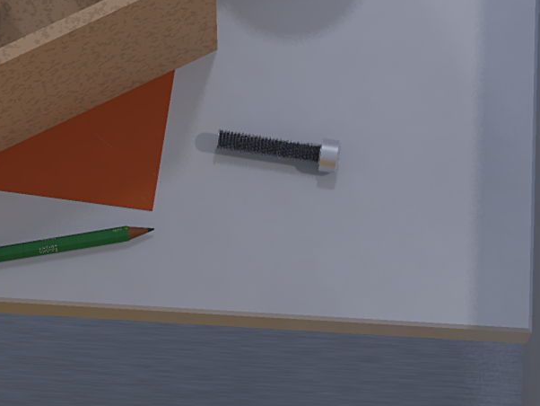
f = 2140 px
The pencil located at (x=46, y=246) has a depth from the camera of 46.5 inches.
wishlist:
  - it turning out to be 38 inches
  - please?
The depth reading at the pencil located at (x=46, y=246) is 46.5 inches.
